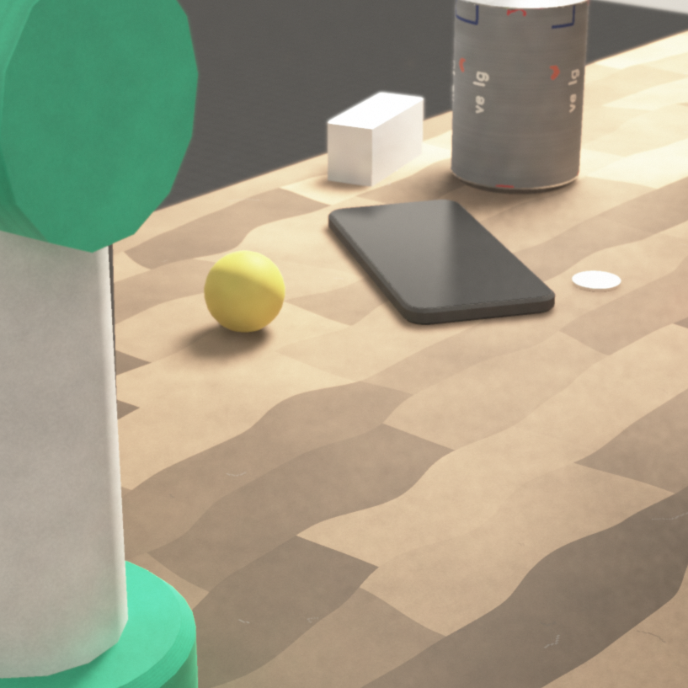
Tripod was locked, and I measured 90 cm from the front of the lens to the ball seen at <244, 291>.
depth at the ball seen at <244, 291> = 90 cm
